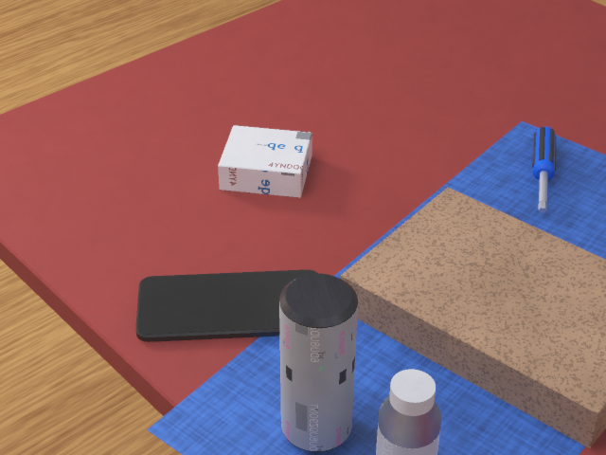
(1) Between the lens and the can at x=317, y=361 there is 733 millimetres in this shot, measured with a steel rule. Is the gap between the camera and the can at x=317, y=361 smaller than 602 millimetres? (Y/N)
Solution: N
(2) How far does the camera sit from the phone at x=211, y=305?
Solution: 907 millimetres
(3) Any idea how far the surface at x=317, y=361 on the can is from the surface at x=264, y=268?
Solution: 235 millimetres
